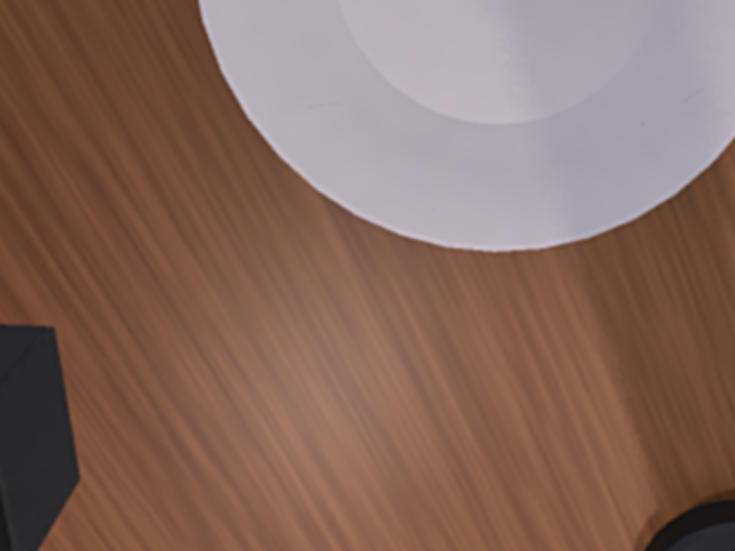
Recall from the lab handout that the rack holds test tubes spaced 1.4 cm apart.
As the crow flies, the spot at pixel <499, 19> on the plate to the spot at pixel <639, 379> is 17.3 cm.
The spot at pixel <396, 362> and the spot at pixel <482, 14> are 16 cm apart.
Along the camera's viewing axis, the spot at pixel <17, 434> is 12.8 cm out.
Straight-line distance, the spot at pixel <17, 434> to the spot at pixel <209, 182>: 32.5 cm.
